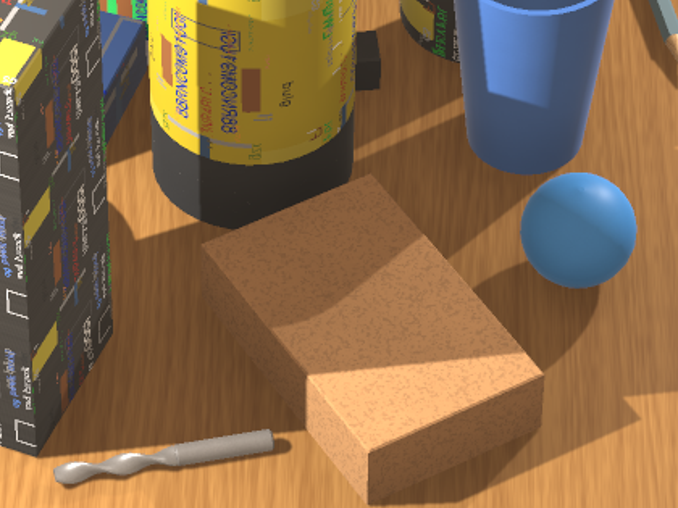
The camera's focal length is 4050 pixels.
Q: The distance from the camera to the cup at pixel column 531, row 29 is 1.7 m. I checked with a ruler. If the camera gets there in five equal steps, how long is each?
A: 0.34 m
